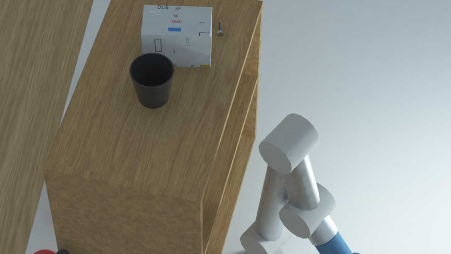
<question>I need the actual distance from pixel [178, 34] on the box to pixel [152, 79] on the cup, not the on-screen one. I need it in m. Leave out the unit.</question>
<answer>0.11</answer>
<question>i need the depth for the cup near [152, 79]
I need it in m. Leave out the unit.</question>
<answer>2.59</answer>
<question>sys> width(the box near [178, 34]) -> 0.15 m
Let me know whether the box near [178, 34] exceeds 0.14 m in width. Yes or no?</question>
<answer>yes</answer>
